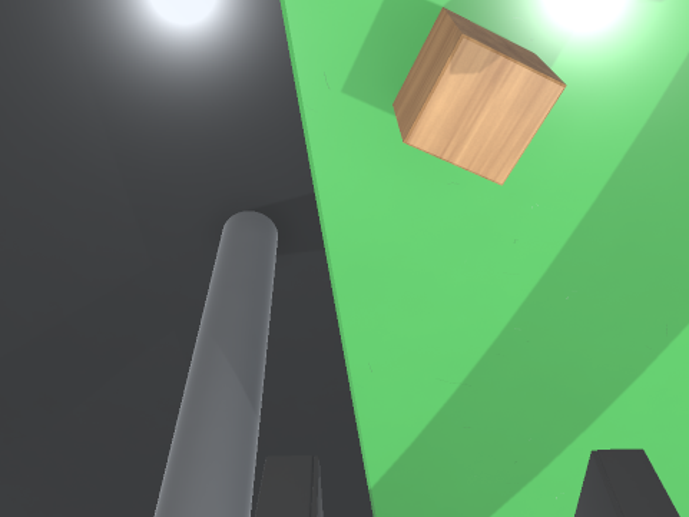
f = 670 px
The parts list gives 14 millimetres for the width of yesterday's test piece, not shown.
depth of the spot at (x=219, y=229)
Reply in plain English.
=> It's about 1093 millimetres away.
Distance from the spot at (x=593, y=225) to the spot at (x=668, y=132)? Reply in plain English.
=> About 55 millimetres apart.
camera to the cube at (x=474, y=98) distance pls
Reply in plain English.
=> It's roughly 247 millimetres from the lens.
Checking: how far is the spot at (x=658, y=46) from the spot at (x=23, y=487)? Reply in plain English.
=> The distance is about 1494 millimetres.
